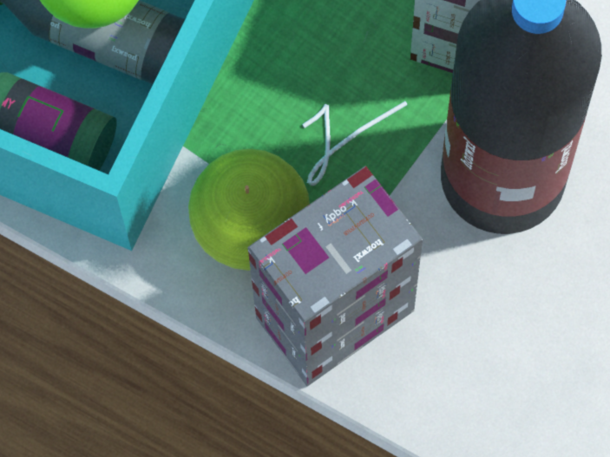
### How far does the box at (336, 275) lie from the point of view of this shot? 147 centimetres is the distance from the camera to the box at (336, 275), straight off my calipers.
147 centimetres

